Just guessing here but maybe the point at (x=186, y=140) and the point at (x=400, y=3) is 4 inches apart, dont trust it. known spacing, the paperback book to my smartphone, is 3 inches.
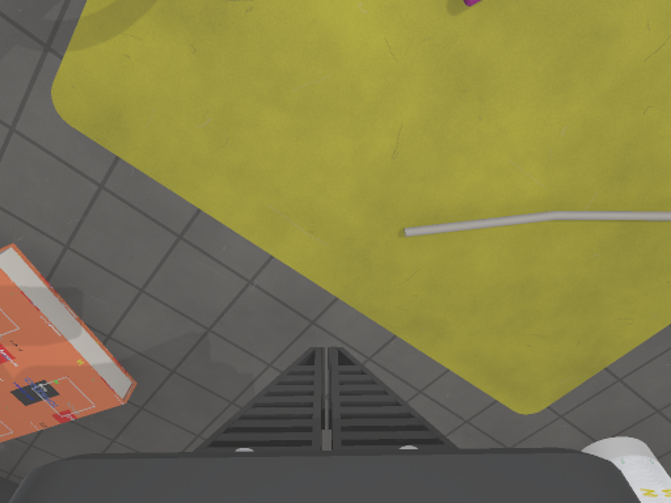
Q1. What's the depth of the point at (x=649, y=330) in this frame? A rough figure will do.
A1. Around 10 inches.

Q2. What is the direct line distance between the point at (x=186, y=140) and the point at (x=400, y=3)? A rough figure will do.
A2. Around 5 inches.

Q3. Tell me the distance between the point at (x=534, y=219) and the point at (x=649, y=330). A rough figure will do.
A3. Looks like 5 inches.

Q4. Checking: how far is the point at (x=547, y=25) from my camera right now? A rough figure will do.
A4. Close to 7 inches.

